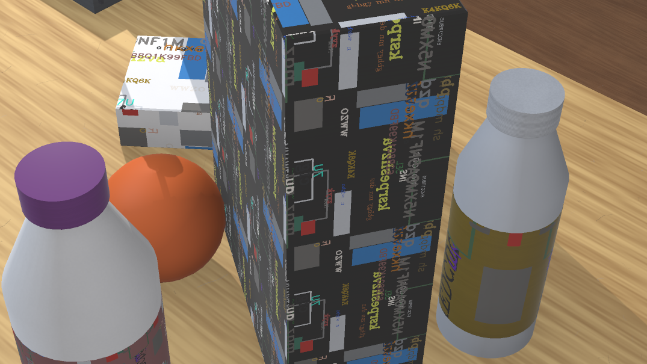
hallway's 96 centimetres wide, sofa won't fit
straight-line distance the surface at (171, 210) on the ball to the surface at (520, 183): 16.4 centimetres.
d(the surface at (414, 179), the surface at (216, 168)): 19.2 centimetres.
